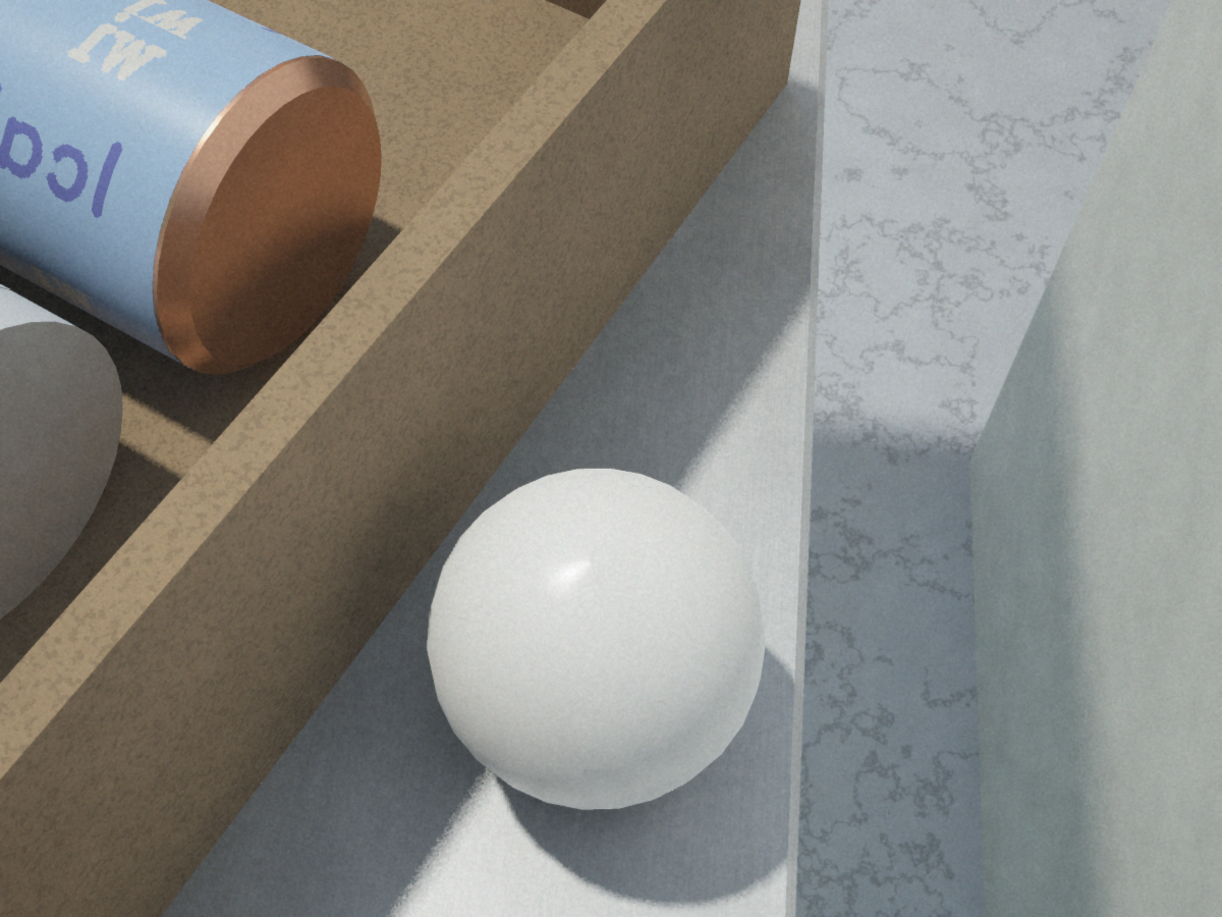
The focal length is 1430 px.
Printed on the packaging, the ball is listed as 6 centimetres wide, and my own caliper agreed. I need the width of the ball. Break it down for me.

Actual span = 6.0 cm (given)
So the width is 6.0 cm.
